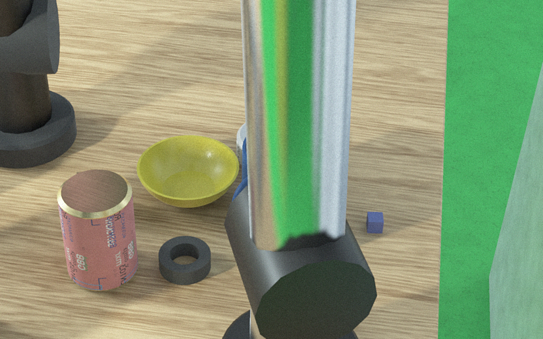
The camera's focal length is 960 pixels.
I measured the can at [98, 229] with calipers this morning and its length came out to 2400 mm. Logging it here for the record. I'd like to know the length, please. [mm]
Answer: Roughly 126 mm. The 2400 mm figure must have the wrong number or unit.
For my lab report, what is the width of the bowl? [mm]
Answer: ~116 mm.
